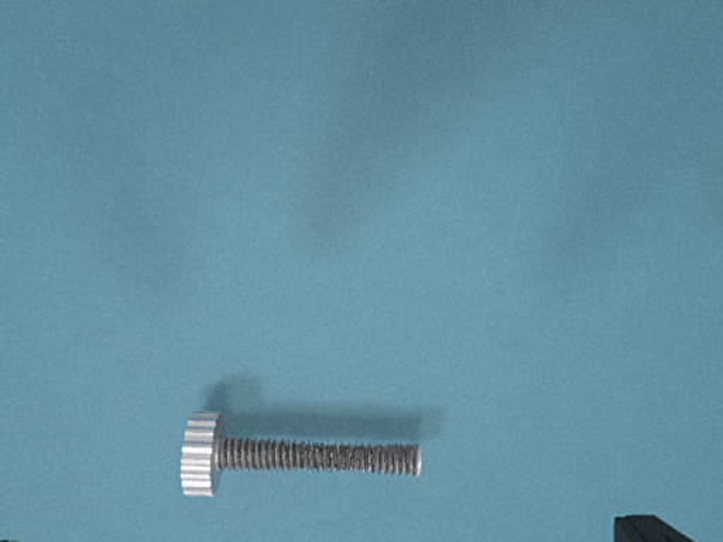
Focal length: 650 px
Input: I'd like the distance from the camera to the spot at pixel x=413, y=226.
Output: 19.4 cm
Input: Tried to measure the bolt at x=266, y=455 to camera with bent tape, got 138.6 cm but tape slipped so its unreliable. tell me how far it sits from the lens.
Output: 18.7 cm
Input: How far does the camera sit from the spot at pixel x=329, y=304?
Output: 19.7 cm
